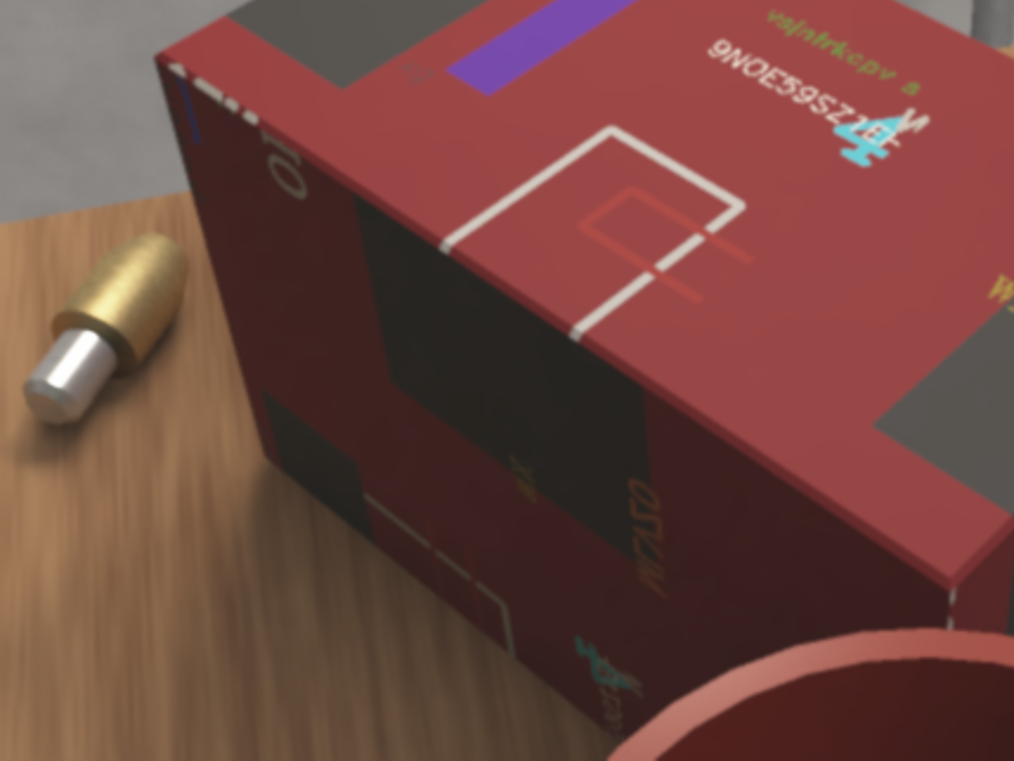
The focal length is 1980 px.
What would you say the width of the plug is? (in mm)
14
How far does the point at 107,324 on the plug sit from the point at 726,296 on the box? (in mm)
135
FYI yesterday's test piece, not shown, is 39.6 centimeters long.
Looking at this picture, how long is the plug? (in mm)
36
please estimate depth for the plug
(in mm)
310
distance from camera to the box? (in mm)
218
